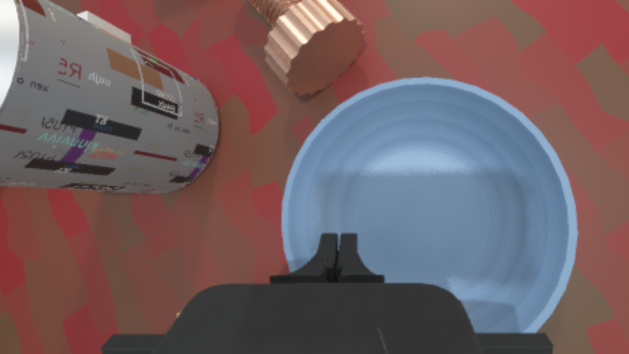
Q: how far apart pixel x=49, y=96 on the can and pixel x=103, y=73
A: 0.9 inches
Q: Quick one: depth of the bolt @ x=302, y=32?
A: 6.1 inches
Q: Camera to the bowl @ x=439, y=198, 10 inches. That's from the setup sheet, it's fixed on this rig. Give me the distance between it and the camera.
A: 10 inches
